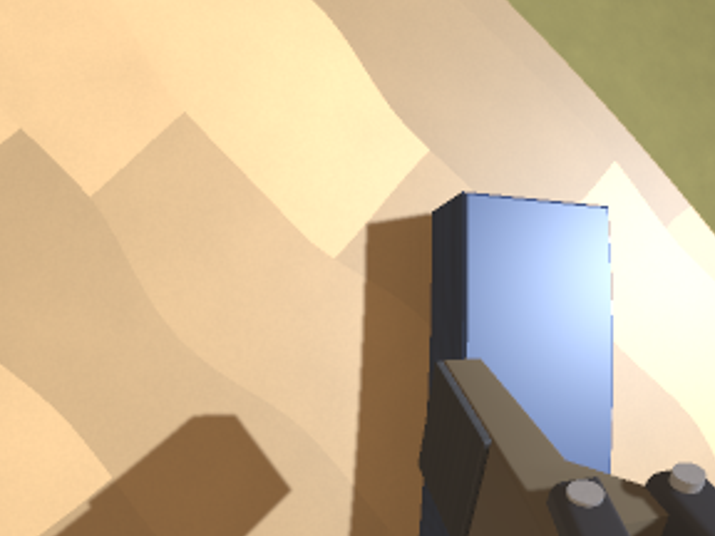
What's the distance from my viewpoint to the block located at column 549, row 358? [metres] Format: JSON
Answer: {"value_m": 0.15}
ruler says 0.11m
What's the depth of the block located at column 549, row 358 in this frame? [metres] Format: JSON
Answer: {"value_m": 0.11}
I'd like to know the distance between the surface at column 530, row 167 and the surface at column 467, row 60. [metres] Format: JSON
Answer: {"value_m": 0.02}
